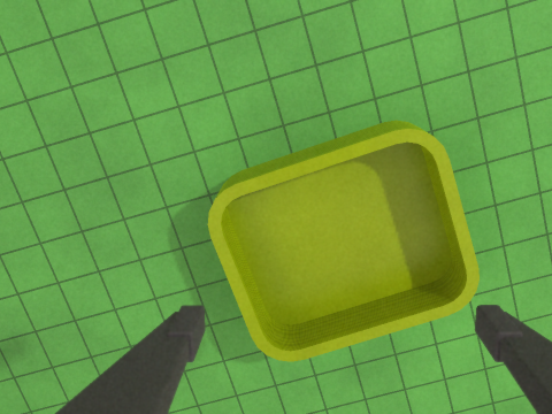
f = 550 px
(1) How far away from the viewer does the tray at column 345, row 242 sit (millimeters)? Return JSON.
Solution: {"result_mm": 253}
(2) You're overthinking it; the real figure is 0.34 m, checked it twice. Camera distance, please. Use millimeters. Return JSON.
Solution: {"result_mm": 340}
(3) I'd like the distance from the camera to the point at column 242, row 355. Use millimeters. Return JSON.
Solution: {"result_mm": 369}
